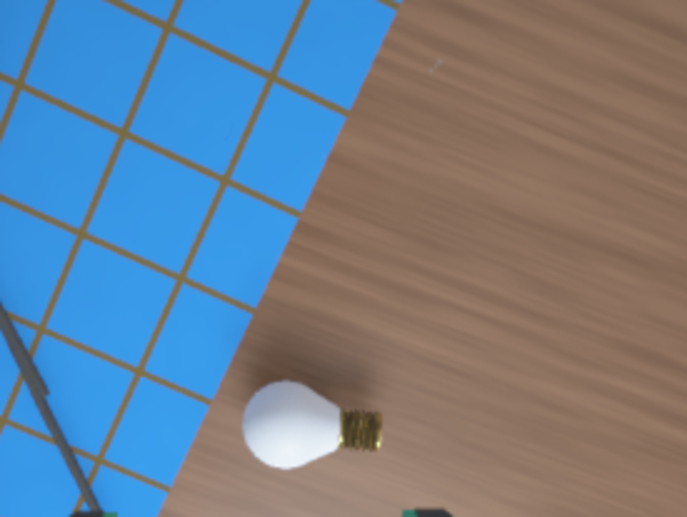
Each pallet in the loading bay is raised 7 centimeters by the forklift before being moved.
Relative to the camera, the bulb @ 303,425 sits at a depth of 25 centimeters.
